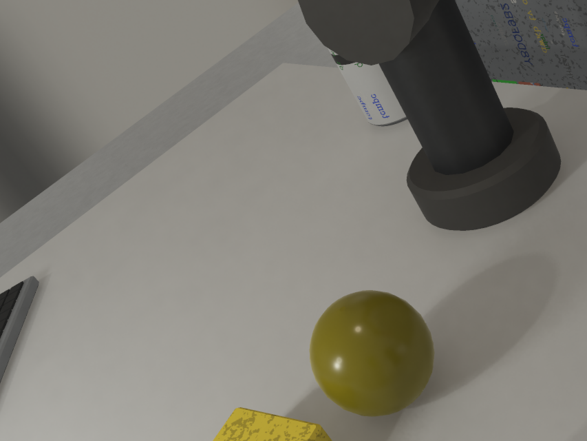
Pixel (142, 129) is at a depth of 4518 mm.
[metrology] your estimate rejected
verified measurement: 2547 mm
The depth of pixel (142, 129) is 2547 mm.
